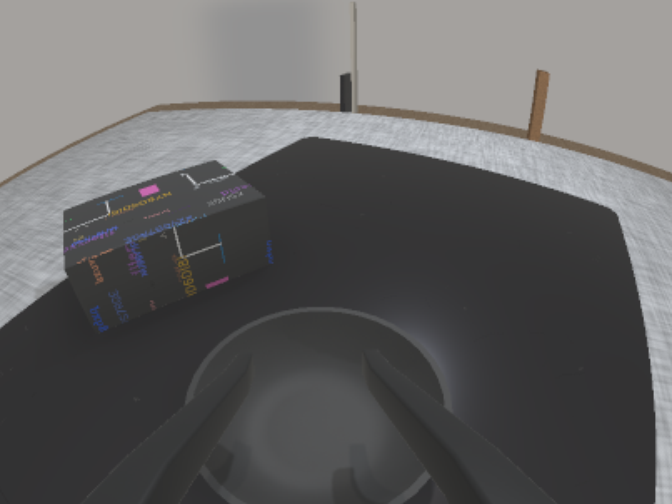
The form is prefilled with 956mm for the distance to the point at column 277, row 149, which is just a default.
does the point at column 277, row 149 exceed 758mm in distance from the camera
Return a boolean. false
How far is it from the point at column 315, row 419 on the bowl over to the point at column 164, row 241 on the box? 129mm
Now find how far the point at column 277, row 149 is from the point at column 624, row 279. 400mm
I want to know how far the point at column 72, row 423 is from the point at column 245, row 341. 102mm
